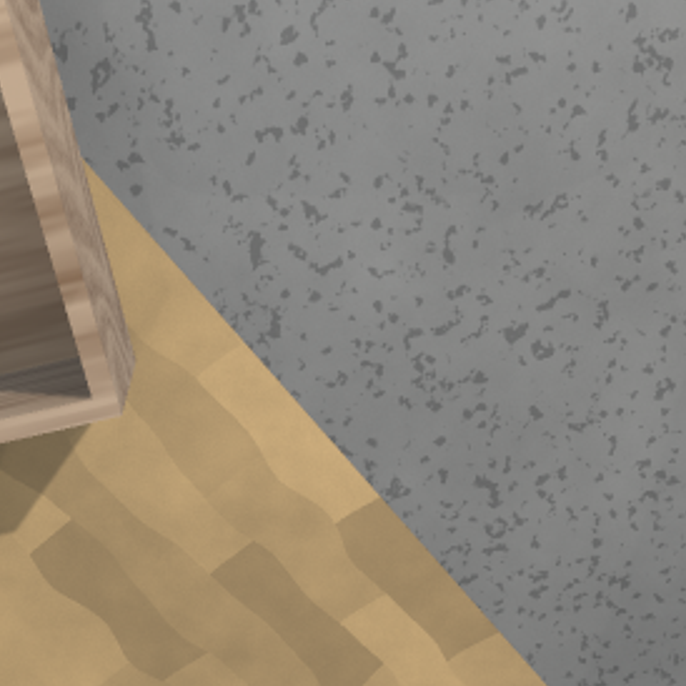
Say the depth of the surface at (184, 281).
0.279 metres
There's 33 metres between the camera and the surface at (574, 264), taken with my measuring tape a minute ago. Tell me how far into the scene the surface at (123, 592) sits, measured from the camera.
0.301 metres
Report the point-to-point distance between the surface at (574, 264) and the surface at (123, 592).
0.214 metres
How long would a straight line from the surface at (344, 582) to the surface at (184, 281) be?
0.14 metres
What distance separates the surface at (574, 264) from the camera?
I think there's been a mix-up: it looks like 0.307 metres, not 33 metres.
